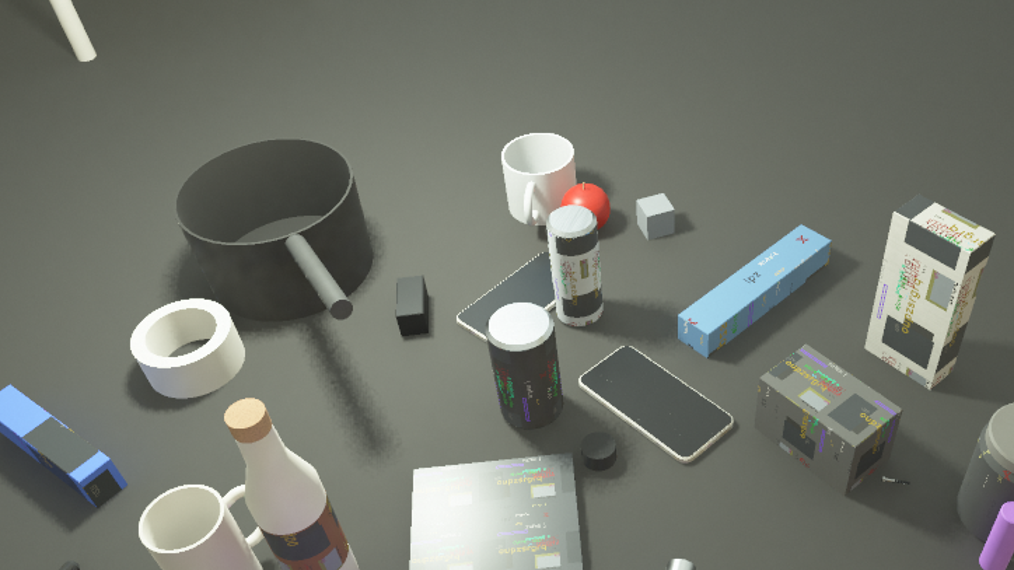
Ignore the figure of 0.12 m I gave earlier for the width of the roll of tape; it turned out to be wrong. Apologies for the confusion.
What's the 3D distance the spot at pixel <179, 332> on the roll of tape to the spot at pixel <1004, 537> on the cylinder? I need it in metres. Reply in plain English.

0.88 m

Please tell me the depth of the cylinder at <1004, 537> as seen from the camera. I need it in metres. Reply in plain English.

The cylinder at <1004, 537> sits about 0.84 m away.

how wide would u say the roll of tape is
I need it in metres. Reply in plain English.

Looks like 0.1 m.

